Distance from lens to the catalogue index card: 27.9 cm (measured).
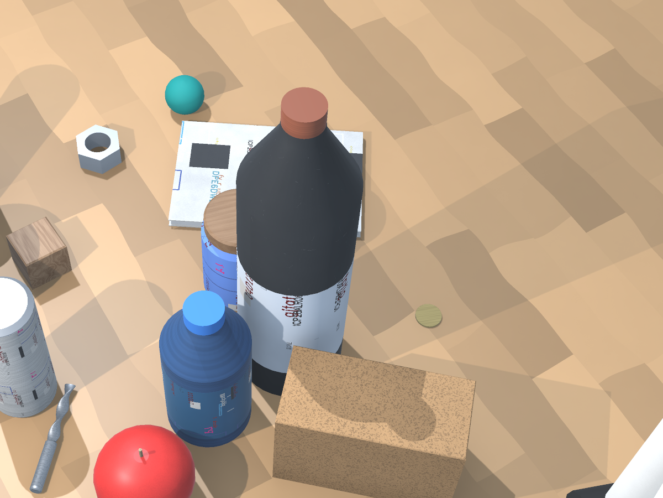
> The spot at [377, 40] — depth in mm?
1202 millimeters
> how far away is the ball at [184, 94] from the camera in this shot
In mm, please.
1097 millimeters
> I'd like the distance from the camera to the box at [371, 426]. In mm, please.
836 millimeters
